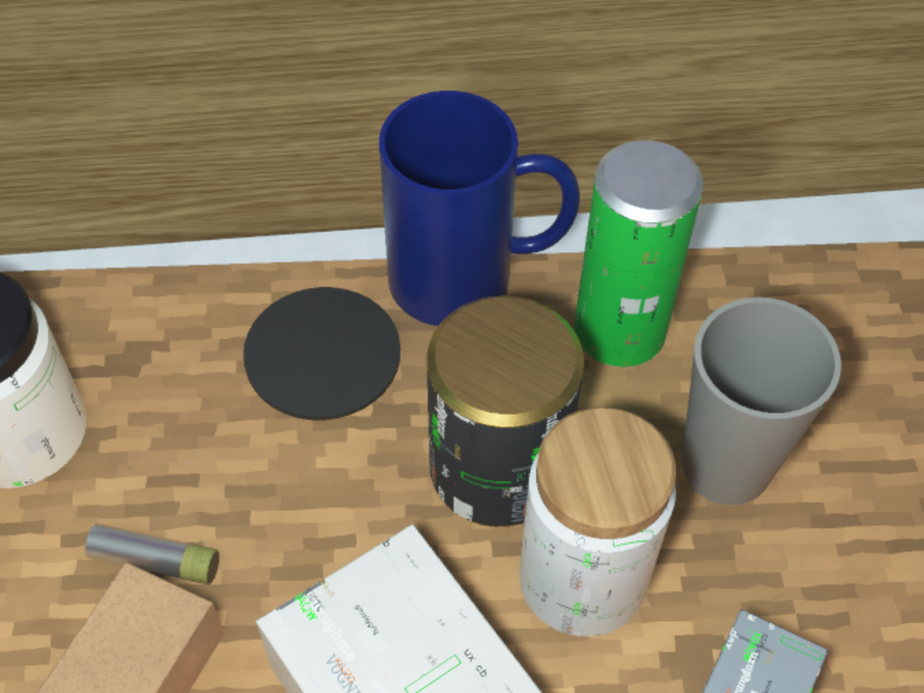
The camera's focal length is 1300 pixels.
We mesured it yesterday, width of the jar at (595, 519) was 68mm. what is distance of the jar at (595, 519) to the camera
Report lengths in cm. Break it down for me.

Actual size ≈ 6.8 cm, as given
Opposite edges: (527, 500), (661, 542)
Size in the image = √((661 − 527)² + (542 − 500)²) = 140 px
Distance from the camera = focal length × actual size ÷ size in the image = 1300 × 6.8 ÷ 140 = 63.1 cm
